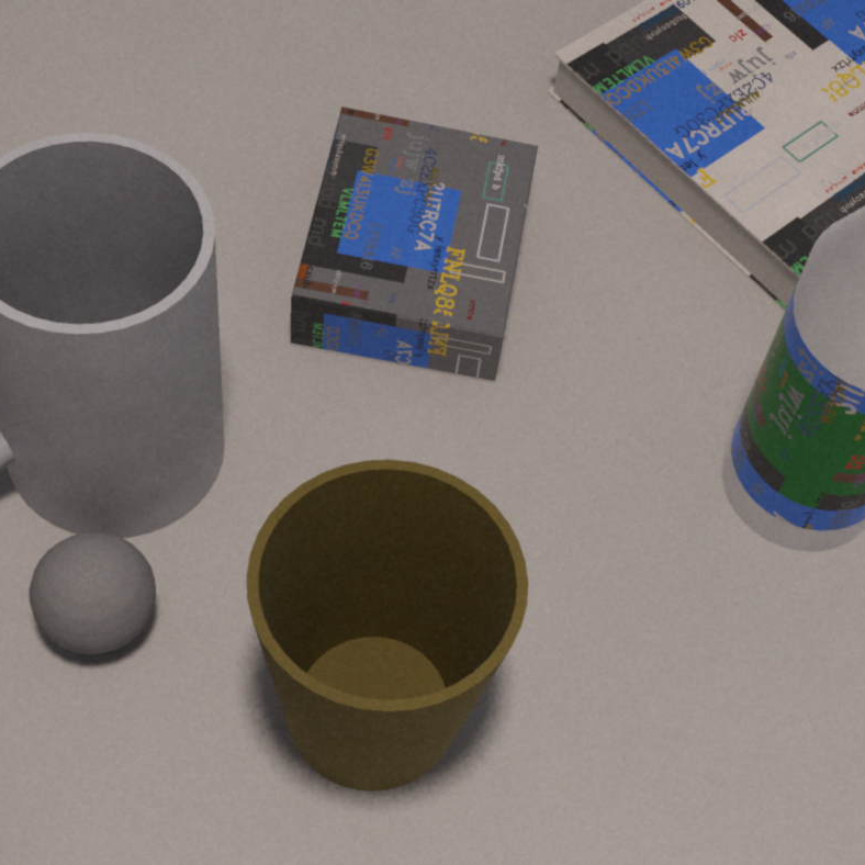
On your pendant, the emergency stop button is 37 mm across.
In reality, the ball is 34 mm wide.
